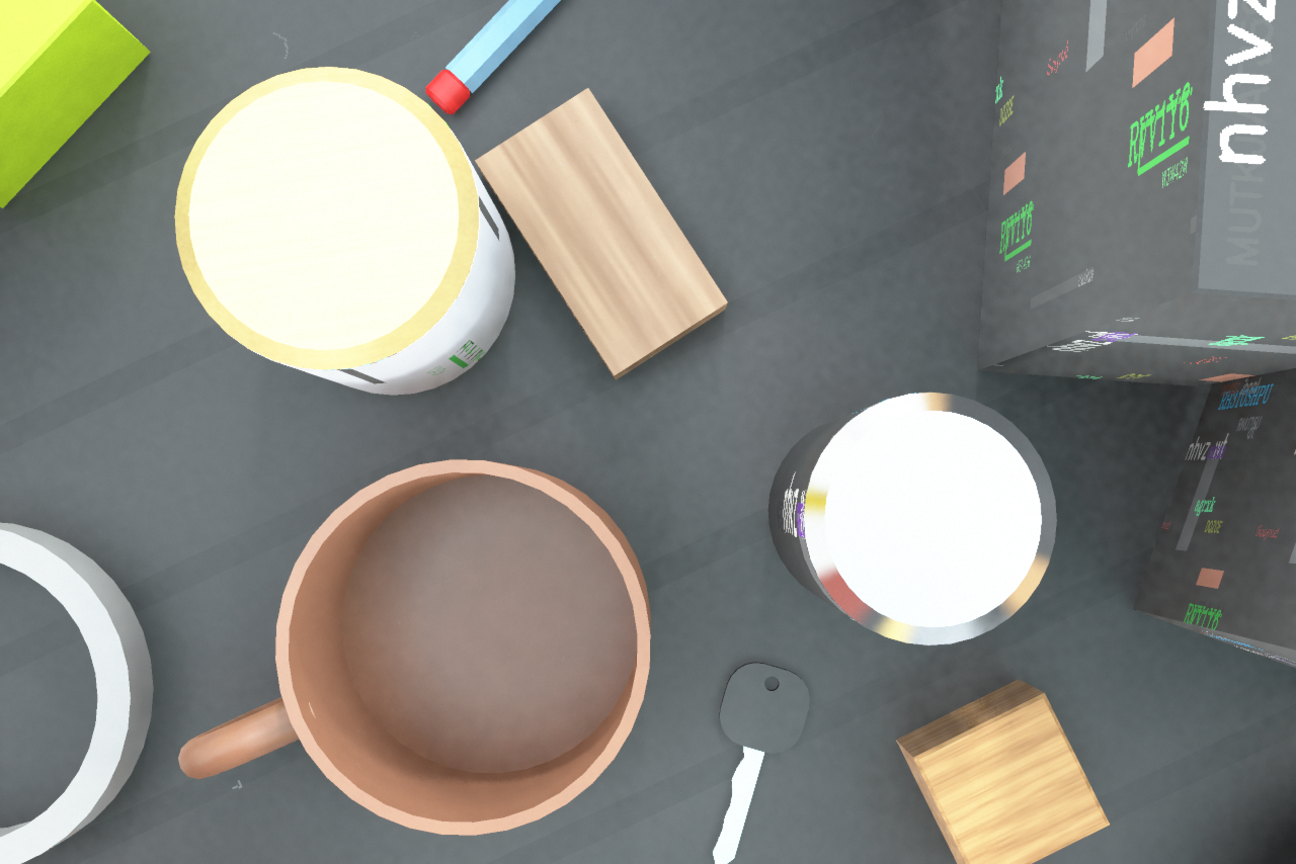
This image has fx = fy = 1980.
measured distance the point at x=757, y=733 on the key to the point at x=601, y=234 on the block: 5.6 in
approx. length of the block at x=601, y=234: 2.7 in
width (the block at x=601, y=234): 1.4 in
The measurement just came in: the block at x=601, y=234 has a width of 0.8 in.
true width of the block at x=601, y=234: 0.8 in
